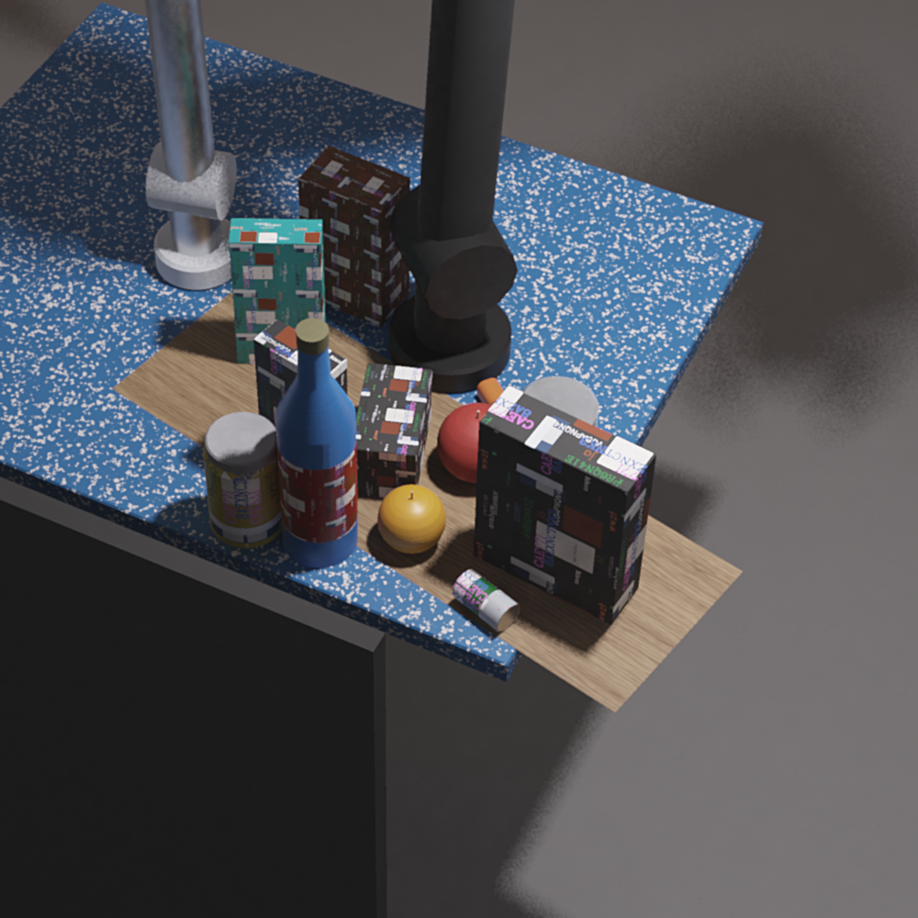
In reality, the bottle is 0.07 m wide.
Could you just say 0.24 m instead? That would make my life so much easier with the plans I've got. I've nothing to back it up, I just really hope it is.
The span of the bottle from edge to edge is 0.07 m.
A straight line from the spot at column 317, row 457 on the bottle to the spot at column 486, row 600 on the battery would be 0.22 m long.
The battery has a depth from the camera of 2.18 m.
